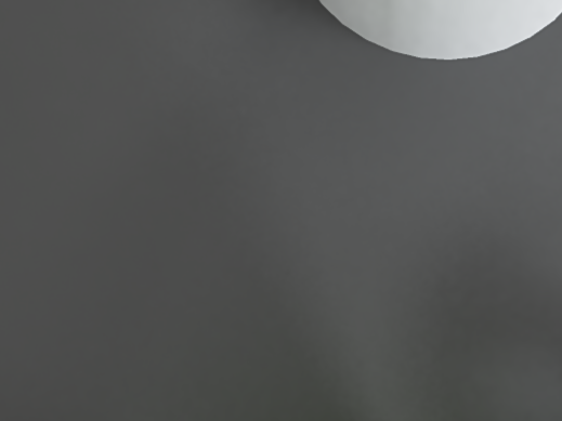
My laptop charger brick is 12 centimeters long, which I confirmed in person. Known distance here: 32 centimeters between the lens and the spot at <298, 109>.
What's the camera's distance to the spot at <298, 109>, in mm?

The depth is 320 mm.

